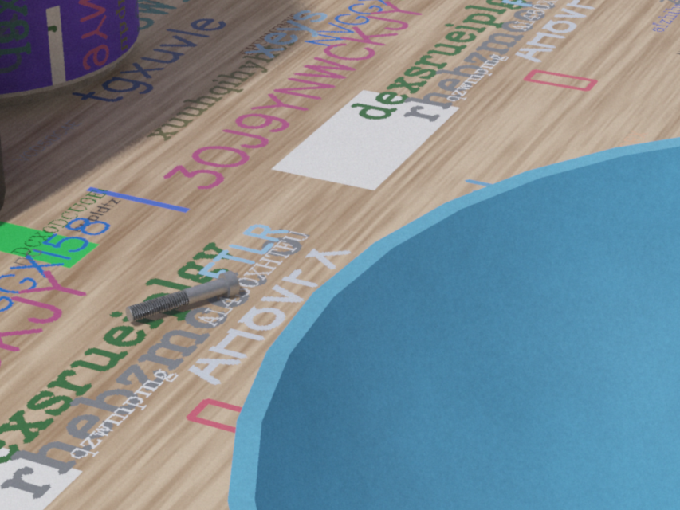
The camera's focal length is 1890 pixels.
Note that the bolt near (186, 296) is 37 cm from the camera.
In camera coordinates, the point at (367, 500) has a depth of 26.1 cm.
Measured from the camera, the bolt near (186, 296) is 37 cm away.
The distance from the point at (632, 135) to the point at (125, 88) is 12.4 cm.
